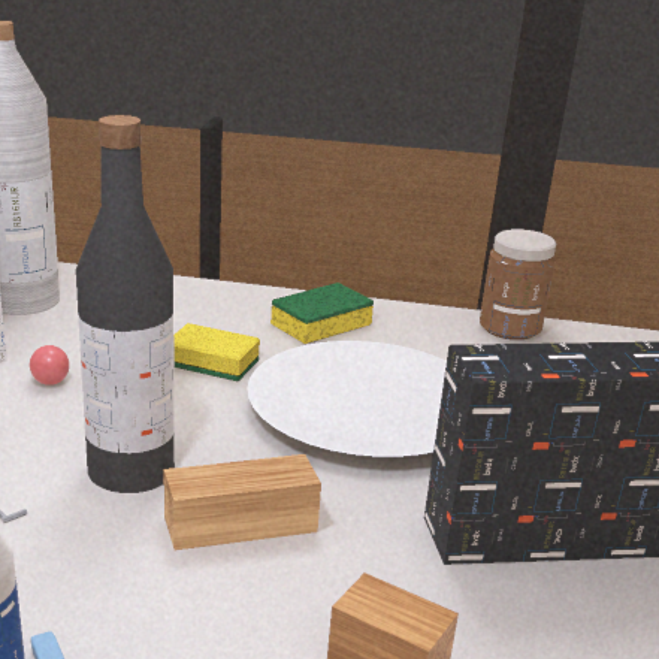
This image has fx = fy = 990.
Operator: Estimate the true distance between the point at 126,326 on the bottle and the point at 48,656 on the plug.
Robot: 25.4 cm
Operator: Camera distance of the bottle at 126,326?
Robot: 76 cm
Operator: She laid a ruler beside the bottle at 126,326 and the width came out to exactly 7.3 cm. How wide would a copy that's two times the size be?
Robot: 14.6 cm
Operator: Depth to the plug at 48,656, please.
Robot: 65.4 cm
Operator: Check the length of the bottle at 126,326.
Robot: 30.6 cm
